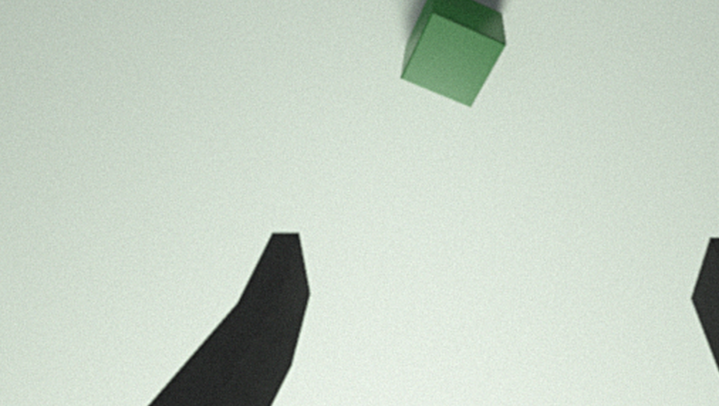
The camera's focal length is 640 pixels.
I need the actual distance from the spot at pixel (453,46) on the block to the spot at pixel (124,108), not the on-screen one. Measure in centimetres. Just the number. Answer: 15.8
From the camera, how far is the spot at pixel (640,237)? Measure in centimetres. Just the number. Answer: 31.6
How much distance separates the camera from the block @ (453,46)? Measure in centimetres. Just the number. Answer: 23.1
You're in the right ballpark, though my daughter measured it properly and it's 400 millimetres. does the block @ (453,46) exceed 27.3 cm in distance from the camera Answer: Yes.
